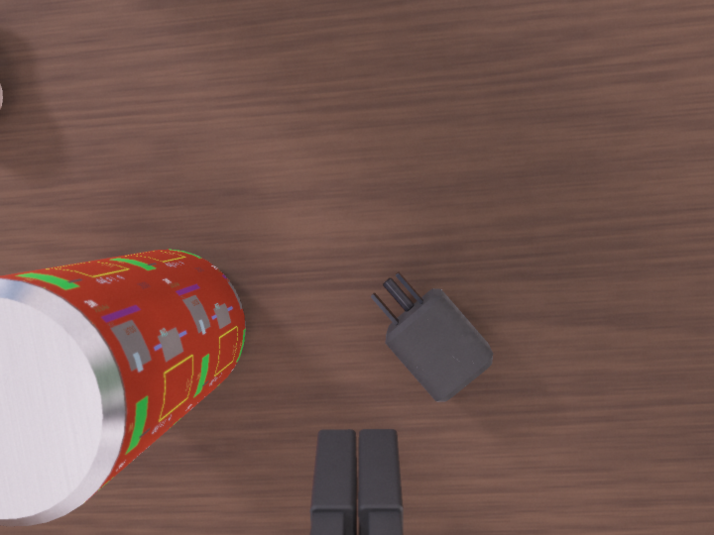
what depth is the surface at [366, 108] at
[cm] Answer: Roughly 27cm
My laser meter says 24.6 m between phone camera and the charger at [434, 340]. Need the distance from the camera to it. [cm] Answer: That 24.6 m doesn't fit this picture. I'd estimate 24.6cm.
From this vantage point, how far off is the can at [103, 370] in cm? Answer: Roughly 16.4cm
